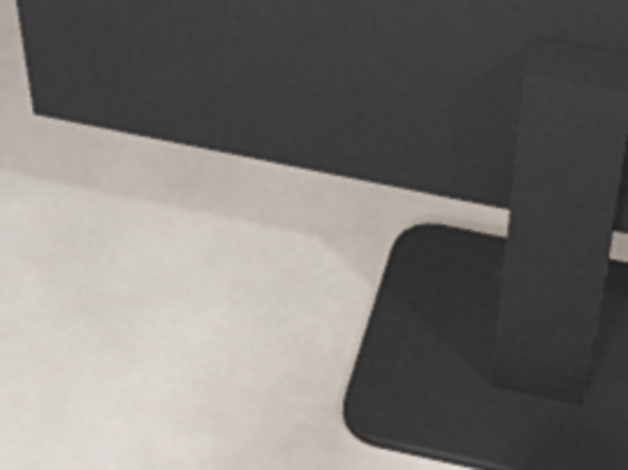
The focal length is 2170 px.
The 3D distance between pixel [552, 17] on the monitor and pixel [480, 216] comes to 32 centimeters.
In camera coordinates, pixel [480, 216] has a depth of 138 centimeters.
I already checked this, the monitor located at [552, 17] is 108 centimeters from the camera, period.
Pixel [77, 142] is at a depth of 142 centimeters.
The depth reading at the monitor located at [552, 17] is 108 centimeters.
